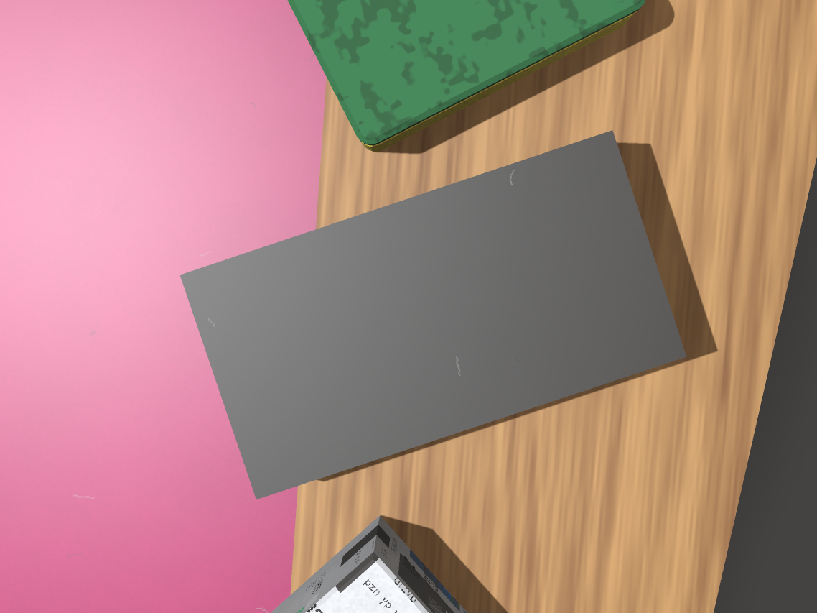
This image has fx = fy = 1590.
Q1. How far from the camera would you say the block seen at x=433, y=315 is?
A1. Looks like 279 millimeters.

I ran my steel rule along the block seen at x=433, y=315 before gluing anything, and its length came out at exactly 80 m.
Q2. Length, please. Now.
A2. It looks closer to 80 millimeters, so I'd double-check that 80 m.

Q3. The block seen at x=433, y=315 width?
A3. 42 millimeters, roughly.

